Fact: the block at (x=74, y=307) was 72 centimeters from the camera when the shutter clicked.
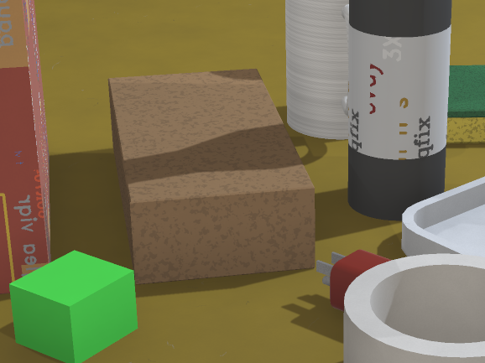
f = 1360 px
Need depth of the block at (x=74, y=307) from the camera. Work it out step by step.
Depth ~ 72.0 cm, as given
Answer: 72.0 cm
